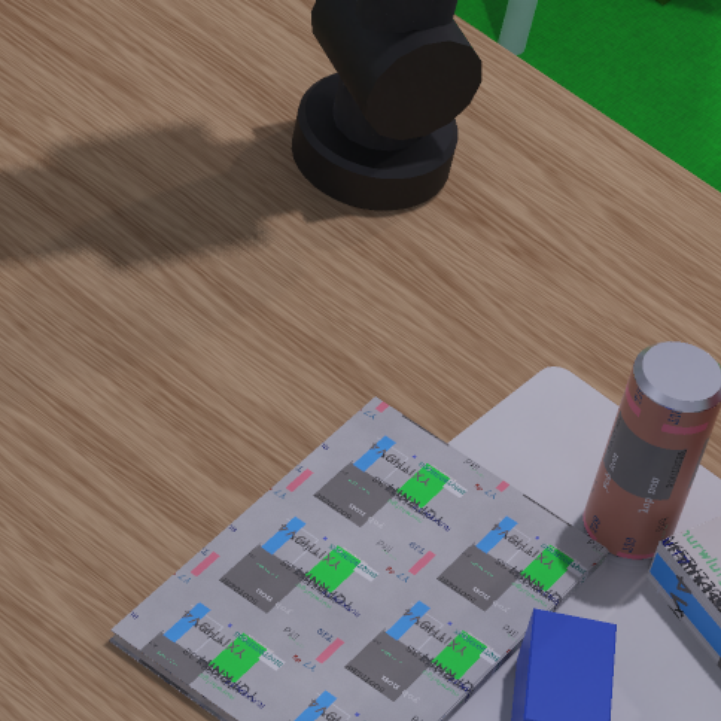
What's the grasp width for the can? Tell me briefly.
0.05 m
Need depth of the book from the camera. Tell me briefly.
Maybe 1.7 m.
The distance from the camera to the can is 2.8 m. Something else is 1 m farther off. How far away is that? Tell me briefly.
Going by the figure you gave, it's 3.8 m.
